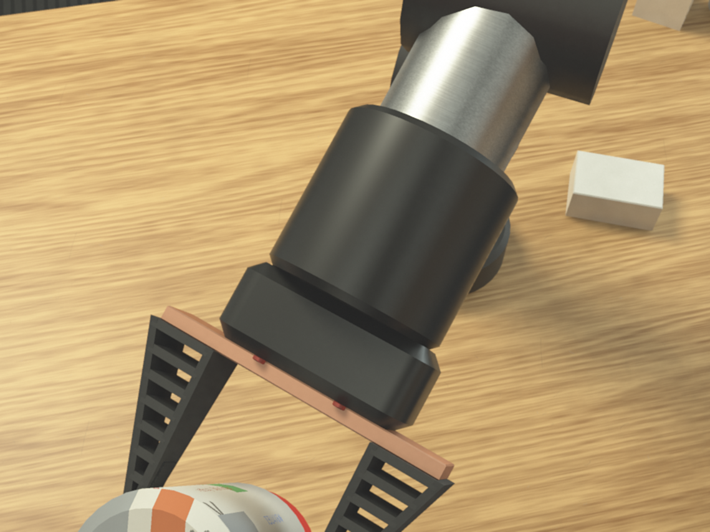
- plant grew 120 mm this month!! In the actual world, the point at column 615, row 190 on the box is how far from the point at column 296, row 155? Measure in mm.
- 238 mm
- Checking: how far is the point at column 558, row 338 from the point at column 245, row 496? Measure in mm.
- 351 mm
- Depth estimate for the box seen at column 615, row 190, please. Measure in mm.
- 682 mm
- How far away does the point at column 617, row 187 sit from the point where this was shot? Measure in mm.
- 683 mm
